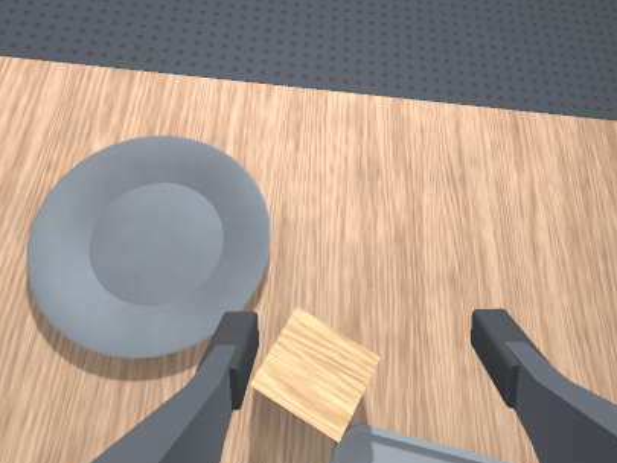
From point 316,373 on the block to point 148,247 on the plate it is 20.5 cm.
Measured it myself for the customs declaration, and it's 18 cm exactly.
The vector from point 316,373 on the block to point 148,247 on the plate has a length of 18 cm.
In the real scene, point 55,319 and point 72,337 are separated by 1.9 cm, point to point.
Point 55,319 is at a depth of 34.3 cm.
